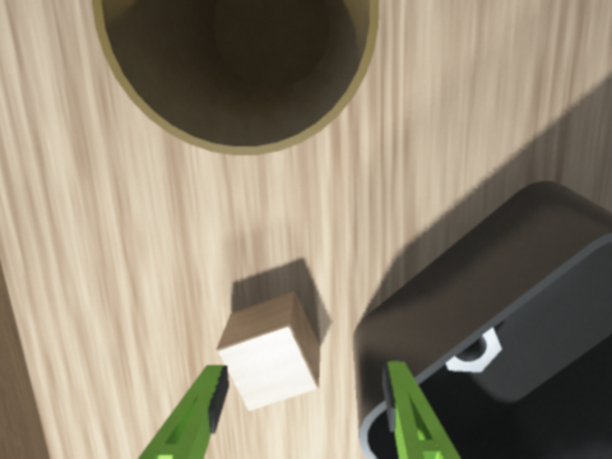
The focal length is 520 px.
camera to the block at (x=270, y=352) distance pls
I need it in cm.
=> 27.3 centimetres.
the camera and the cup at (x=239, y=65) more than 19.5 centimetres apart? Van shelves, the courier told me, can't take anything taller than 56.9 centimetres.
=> Yes.
